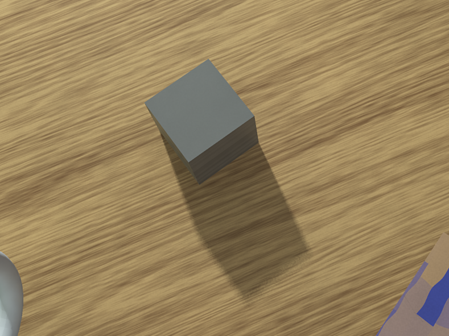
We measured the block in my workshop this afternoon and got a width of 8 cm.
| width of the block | 8 cm |
